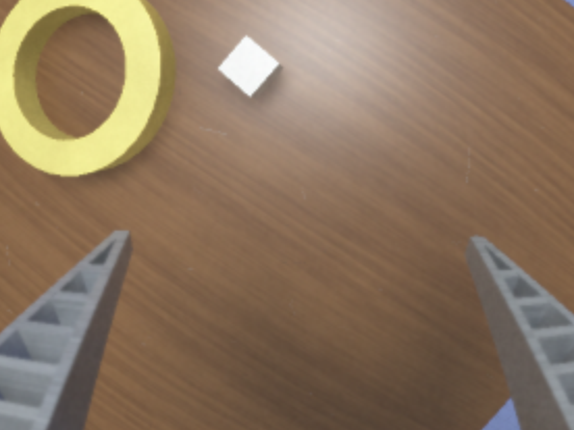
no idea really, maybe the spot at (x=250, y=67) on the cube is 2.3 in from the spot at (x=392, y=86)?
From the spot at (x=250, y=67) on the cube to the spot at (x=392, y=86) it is 3 in.
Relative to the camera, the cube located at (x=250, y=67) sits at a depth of 9.2 in.
